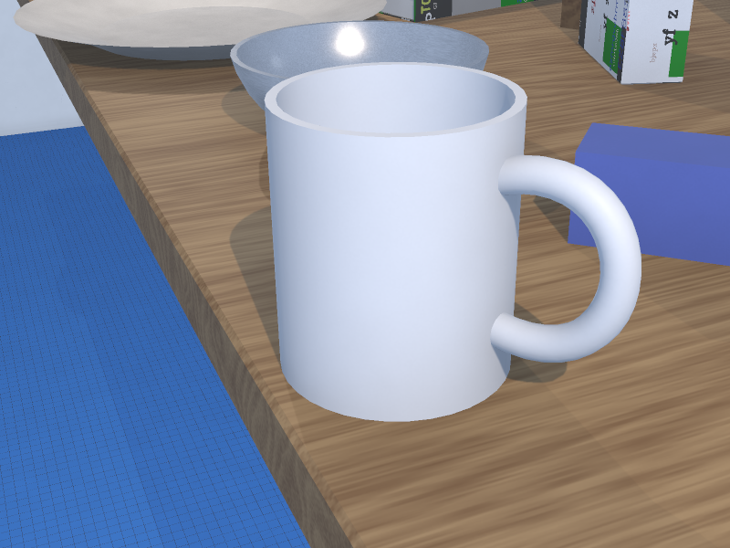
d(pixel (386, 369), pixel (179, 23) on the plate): 19.7 inches
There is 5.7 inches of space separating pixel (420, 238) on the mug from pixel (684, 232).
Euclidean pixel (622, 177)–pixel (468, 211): 4.9 inches
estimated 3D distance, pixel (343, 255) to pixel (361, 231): 0.3 inches
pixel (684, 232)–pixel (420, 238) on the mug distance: 5.7 inches
